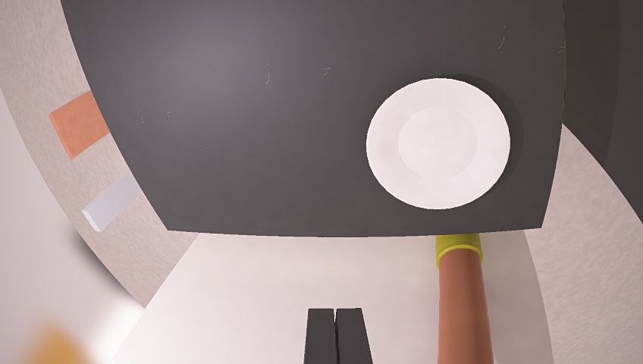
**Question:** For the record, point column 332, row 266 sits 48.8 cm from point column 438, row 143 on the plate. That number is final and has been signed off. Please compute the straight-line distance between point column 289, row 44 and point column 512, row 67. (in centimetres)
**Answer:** 38.8 cm

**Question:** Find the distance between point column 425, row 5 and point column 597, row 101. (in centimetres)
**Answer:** 75.4 cm

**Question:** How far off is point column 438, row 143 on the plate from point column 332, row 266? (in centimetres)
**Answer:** 48.8 cm

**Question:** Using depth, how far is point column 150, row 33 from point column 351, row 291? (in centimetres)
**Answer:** 81.3 cm

